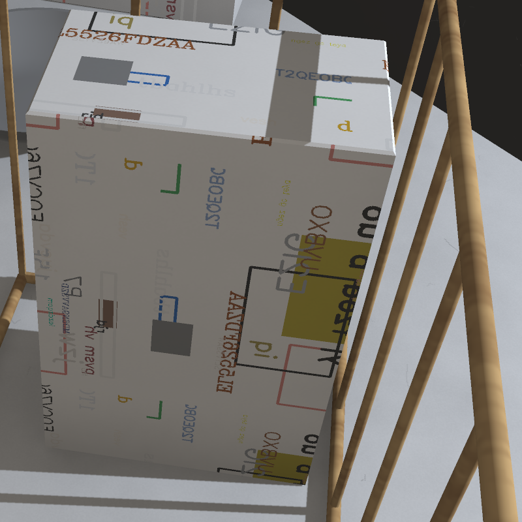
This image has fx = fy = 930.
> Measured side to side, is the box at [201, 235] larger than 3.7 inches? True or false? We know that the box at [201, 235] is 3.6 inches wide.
false
